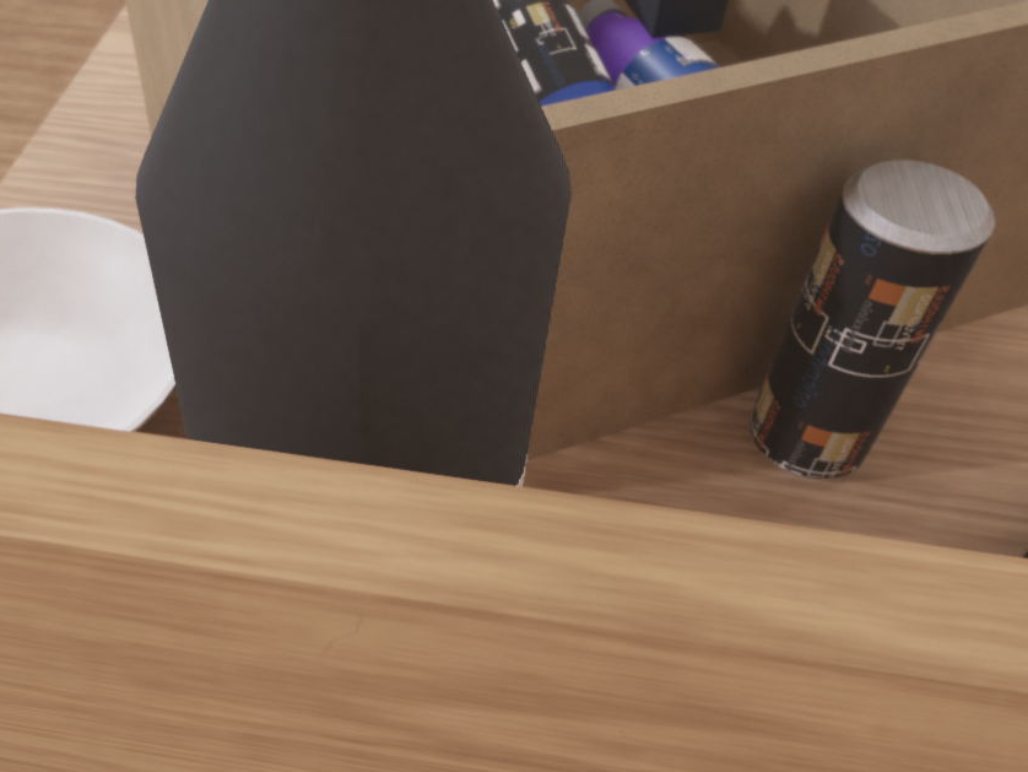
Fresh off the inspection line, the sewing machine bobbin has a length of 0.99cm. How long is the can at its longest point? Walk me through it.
Depth ≈ 42.1 cm
Opposite edges: (776, 464), (941, 167)
Size in the image = √((941 − 776)² + (464 − 167)²) = 340 px
Focal length ≈ 1040 px
True size = depth × size in the image ÷ focal length = 42.1 × 340 ÷ 1040 = 13.8 cm
